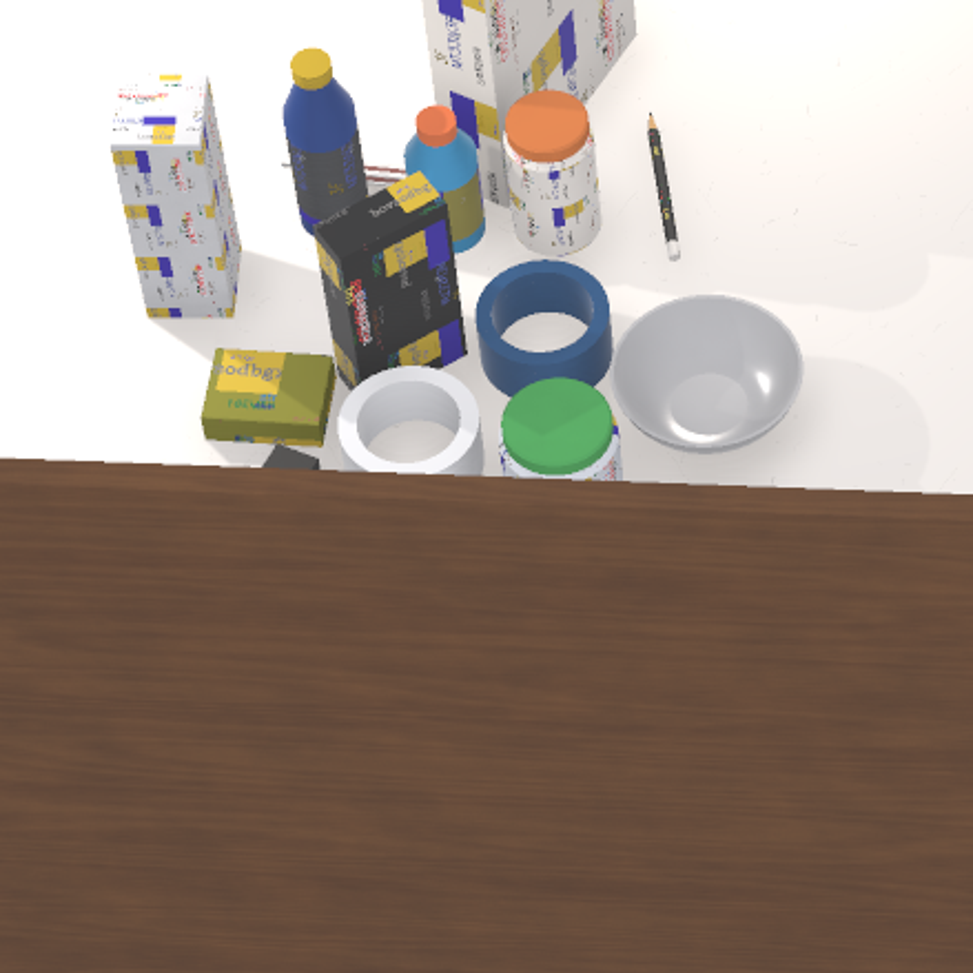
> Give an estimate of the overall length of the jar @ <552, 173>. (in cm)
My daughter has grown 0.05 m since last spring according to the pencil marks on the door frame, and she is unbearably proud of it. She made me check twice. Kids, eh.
~13 cm.
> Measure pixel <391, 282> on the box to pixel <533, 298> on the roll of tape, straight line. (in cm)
~16 cm.
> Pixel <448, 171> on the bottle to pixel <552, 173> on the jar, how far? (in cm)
~8 cm.
